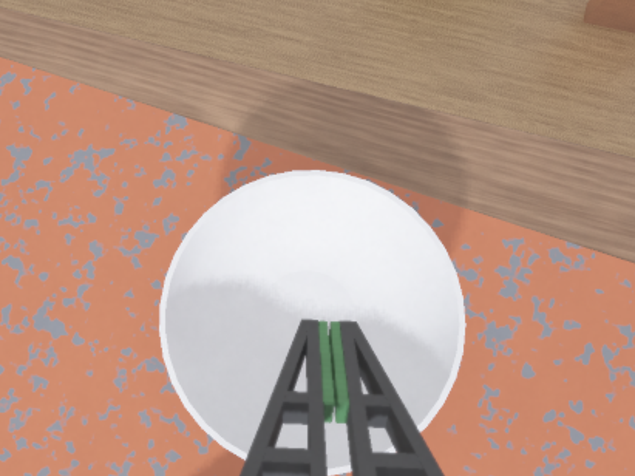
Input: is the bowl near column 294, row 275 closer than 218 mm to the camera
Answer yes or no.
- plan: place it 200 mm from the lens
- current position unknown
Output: no
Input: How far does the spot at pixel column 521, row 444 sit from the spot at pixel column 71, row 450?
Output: 268 mm
